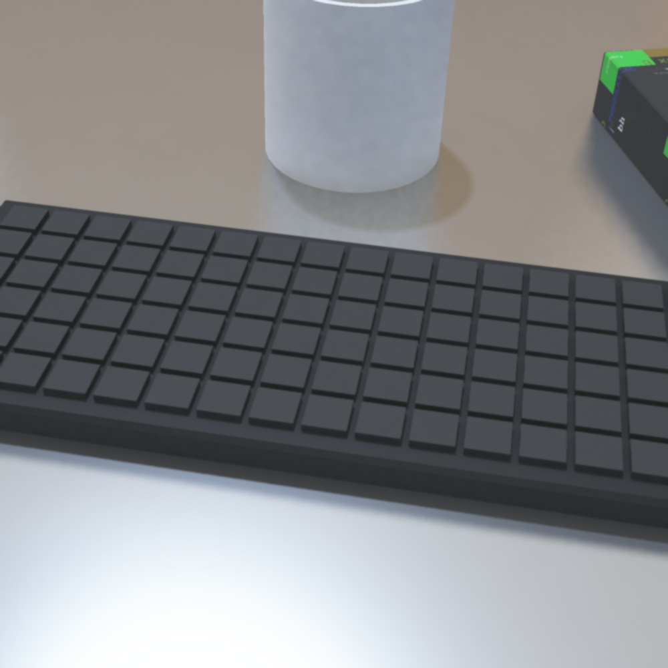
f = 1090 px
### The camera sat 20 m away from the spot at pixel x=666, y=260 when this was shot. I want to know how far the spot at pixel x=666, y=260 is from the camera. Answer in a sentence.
That 20 m doesn't fit this picture. I'd estimate 19.5 inches.

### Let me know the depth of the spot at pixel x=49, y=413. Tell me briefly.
Roughly 15.3 inches.

